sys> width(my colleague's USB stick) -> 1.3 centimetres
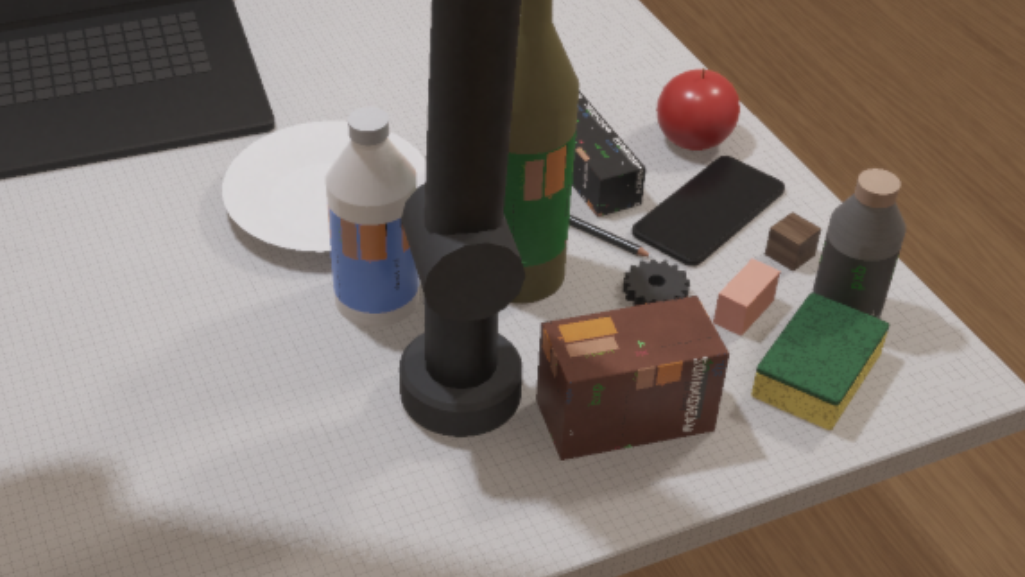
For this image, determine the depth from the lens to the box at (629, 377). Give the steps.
Physical size ≈ 13.9 cm
Edges: (537, 394), (727, 360)
Apparent size = √((727 − 537)² + (394 − 360)²) = 193 px
Focal length ≈ 1430 px
Distance = focal length × physical size / apparent size = 1430 × 13.9 / 193 = 103.0 cm
